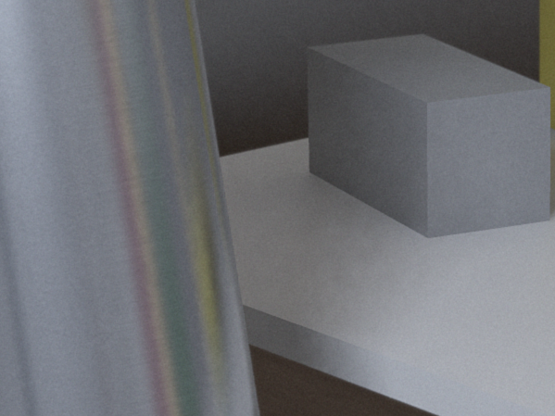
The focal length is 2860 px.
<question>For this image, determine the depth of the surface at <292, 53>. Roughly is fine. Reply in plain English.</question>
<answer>175 inches, roughly.</answer>
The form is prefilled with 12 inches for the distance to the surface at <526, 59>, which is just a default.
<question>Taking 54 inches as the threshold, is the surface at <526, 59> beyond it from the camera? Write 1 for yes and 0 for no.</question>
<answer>1</answer>
